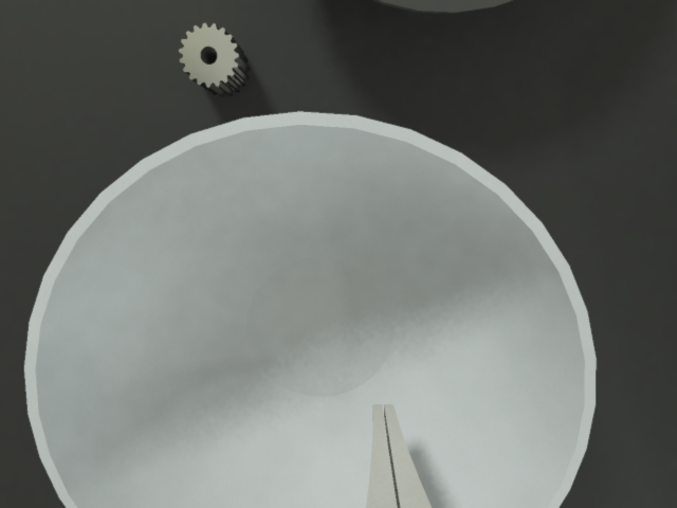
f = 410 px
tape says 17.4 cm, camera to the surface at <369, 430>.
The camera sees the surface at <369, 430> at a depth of 17.4 cm.
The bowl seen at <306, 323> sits 17.2 cm from the camera.
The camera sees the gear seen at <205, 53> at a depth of 14.3 cm.
